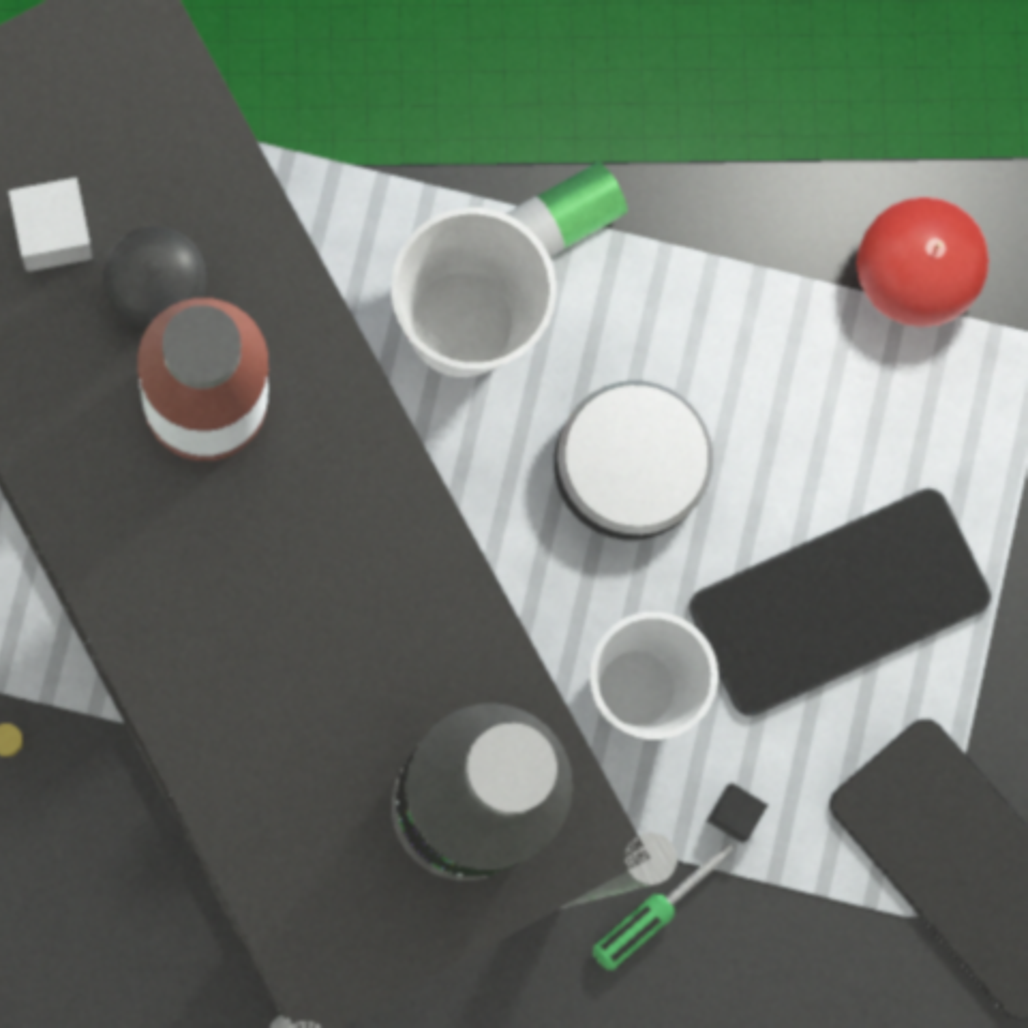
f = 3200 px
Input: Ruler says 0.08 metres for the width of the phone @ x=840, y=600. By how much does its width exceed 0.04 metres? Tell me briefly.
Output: It works out to 0.04 metres.
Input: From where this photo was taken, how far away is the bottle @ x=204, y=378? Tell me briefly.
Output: Depth: 1.31 metres.
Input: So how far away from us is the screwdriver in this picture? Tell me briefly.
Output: It's 1.86 metres away.
